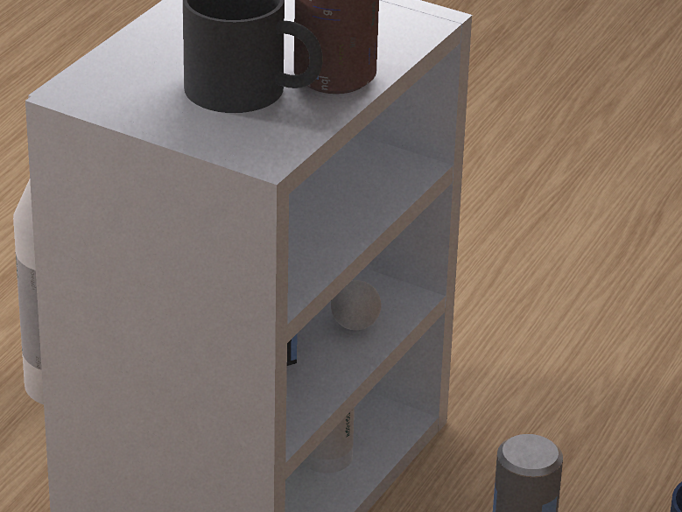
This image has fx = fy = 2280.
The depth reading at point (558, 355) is 2.17 metres.
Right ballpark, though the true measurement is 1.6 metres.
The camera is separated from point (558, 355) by 1.6 metres.
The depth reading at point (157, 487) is 1.37 metres.
